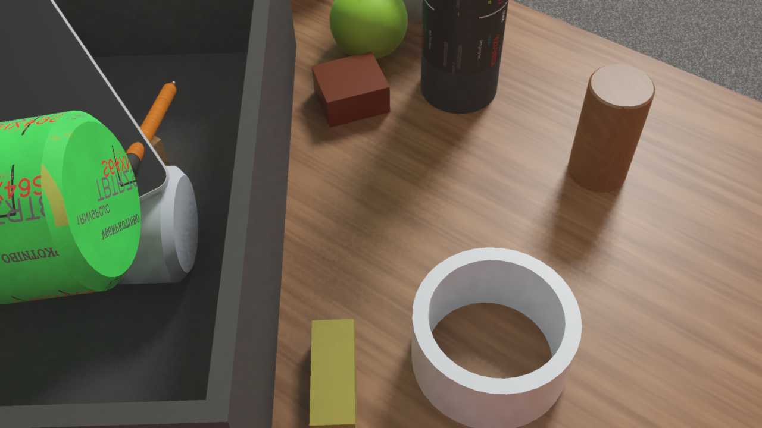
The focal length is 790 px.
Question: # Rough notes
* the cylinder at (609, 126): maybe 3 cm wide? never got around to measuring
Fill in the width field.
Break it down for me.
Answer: Depth: about 51.7 cm
Opposite edges: (579, 118), (639, 138)
Size in the image = sqrt((639 - 579)^2 + (138 - 118)^2) = 63 px
Physical size = depth * size in the image / focal length = 51.7 * 63 / 790 = 4.1 cm
